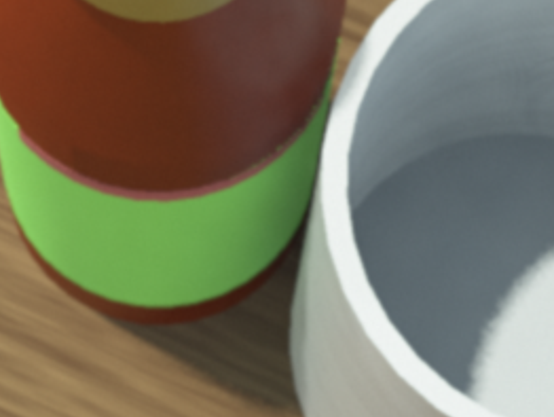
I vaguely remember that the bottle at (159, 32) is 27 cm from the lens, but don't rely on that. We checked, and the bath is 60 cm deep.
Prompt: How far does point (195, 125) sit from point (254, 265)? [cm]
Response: 8.6 centimeters

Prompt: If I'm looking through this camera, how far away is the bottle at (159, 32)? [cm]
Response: 36.4 centimeters

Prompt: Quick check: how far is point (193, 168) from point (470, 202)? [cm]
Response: 10.4 centimeters

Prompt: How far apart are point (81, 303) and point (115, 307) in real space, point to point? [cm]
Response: 1 centimeter

